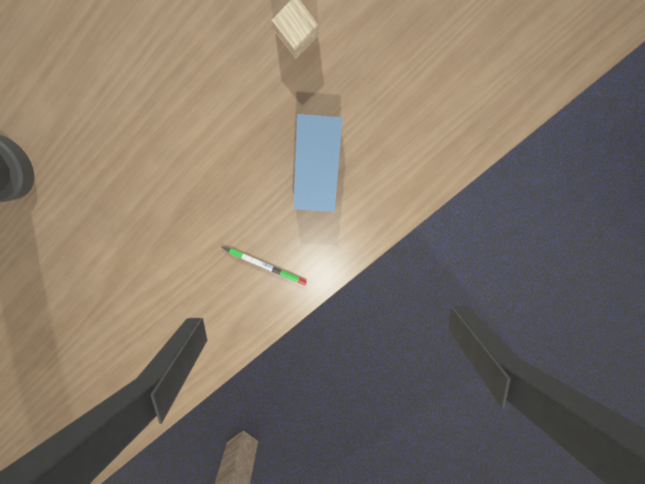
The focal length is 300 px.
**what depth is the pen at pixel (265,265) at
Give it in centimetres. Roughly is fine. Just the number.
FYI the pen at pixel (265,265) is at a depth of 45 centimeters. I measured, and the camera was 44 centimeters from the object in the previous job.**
45

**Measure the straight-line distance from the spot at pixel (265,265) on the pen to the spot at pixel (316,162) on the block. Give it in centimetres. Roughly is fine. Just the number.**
17

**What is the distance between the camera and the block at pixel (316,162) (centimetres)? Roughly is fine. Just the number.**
38

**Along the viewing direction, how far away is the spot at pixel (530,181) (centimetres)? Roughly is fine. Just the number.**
130

